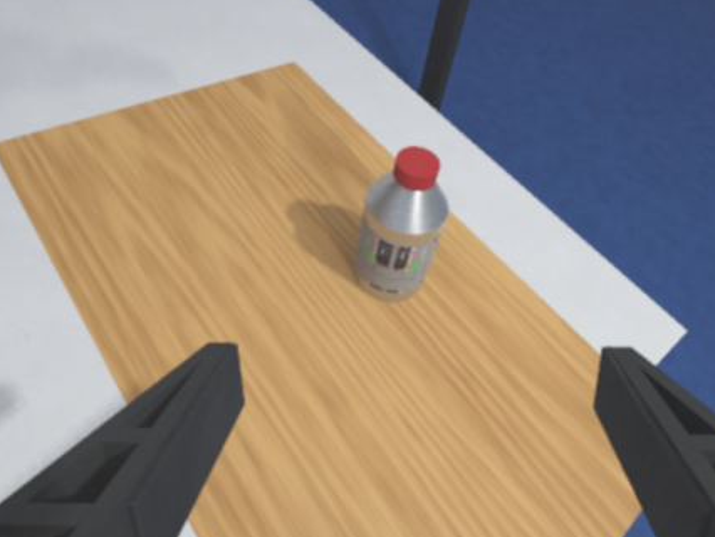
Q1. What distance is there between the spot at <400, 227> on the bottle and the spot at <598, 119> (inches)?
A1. 85.1

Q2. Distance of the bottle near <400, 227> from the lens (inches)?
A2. 13.3

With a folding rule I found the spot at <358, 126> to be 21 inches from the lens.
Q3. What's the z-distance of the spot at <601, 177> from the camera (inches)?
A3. 74.4

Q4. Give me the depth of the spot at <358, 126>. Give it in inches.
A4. 21

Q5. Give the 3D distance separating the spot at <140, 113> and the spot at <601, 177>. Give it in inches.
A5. 72.2

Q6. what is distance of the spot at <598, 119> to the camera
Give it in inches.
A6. 83.2

